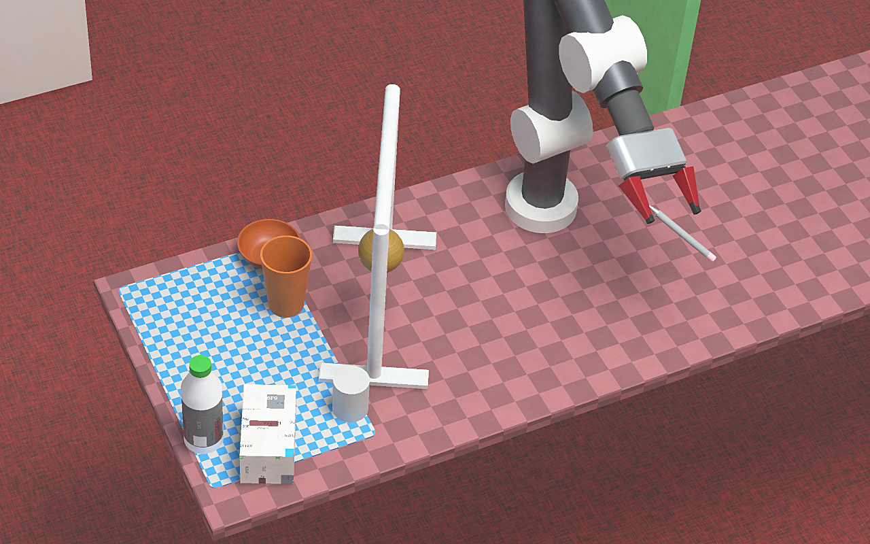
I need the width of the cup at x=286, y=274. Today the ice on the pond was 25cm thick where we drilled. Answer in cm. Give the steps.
Distance from the camera ≈ 299.6 cm
Endpoints: (264, 276), (308, 276)
Size in pixels = 308 - 264 = 44 px
Focal length ≈ 2040 px
Physical size = distance from the camera × size in pixels / focal length = 299.6 × 44 / 2040 = 6.5 cm
